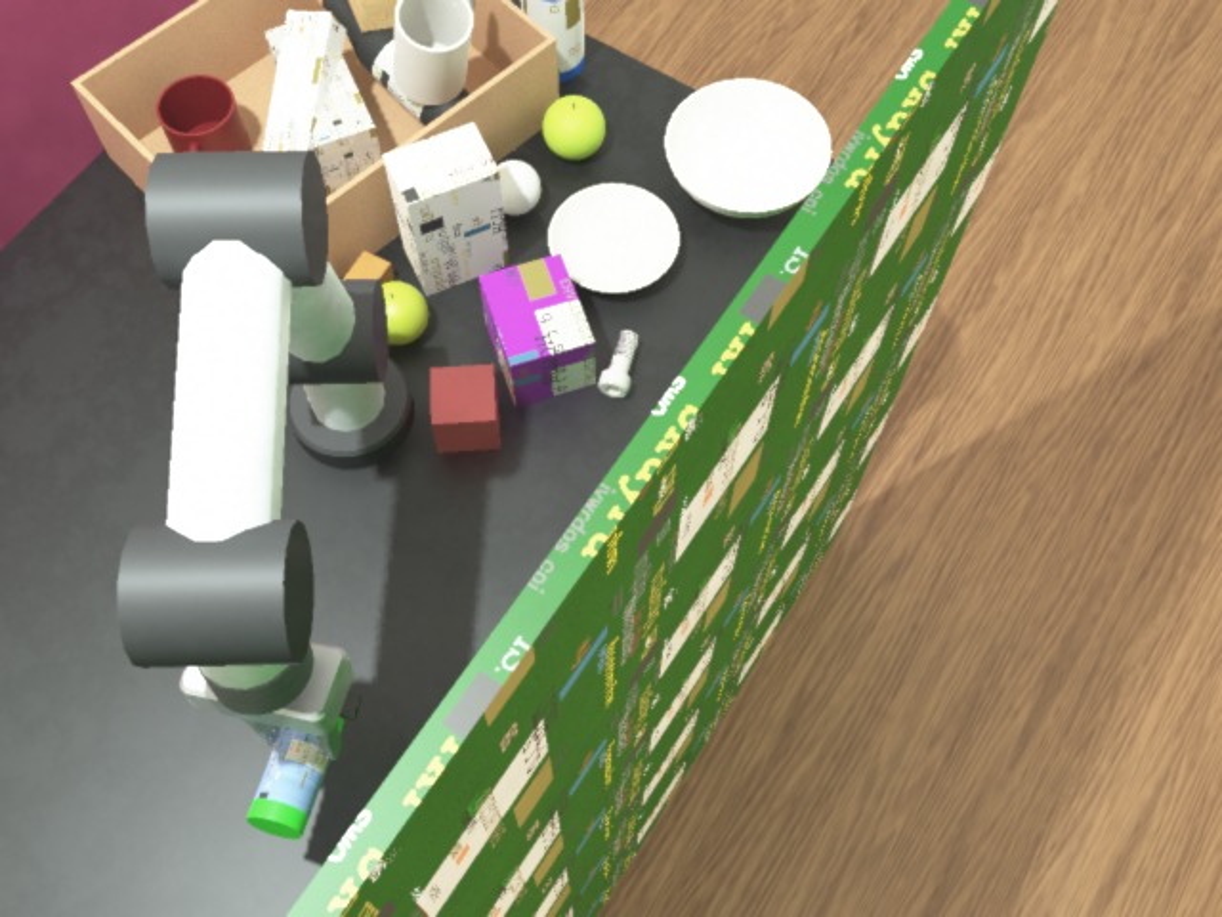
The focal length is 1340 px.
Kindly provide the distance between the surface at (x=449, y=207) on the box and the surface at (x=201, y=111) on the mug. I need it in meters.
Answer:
approximately 0.37 meters
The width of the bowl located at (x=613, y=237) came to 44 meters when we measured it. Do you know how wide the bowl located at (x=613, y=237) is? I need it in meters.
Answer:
Roughly 0.14 meters. The 44 meters figure must have the wrong number or unit.
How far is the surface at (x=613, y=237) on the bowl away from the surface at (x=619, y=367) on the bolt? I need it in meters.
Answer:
approximately 0.17 meters
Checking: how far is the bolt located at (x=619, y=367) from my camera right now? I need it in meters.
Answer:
approximately 1.34 meters
